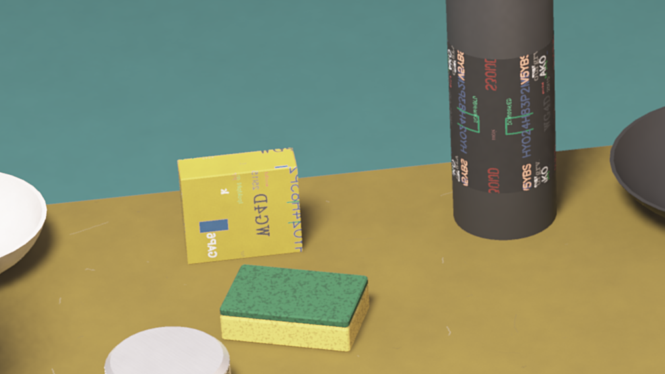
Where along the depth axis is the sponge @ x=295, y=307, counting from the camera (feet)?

approximately 7.6 feet

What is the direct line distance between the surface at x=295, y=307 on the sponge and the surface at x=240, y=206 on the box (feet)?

approximately 0.4 feet

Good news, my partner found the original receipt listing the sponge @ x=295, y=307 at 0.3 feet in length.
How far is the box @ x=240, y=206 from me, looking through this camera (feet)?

approximately 7.3 feet

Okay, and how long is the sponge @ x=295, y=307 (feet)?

0.3 feet

